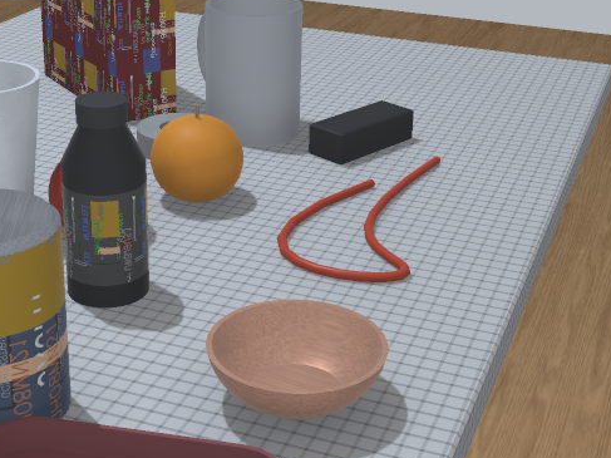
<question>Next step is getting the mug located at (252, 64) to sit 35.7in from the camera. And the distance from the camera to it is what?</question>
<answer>36in.</answer>
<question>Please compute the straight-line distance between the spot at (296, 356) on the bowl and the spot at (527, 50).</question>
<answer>165.4in.</answer>
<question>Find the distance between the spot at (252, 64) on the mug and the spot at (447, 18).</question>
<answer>170.2in.</answer>
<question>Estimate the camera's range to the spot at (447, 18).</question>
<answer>201in.</answer>
